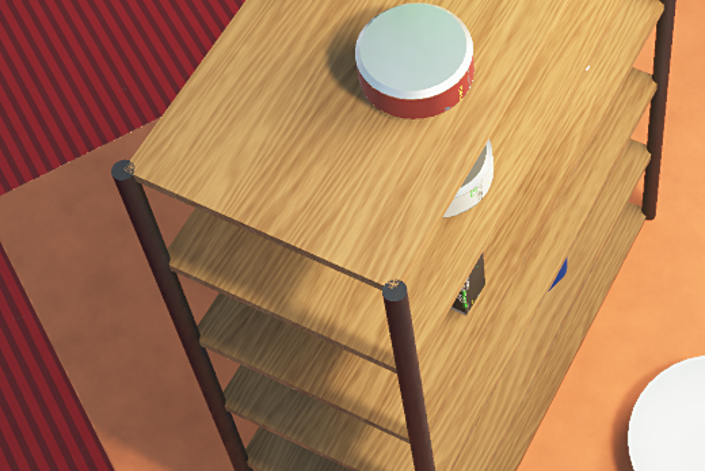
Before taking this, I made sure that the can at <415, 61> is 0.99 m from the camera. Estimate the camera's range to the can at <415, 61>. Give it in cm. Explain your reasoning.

Distance = 99.0 cm (your figure)
No estimate is needed, so the answer is 99.0 cm.
